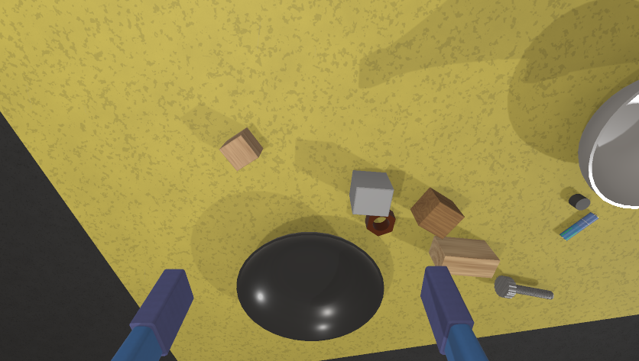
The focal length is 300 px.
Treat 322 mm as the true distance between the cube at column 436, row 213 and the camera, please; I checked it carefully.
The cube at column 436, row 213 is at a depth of 322 mm.
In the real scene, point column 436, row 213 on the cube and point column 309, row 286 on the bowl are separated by 201 mm, point to point.
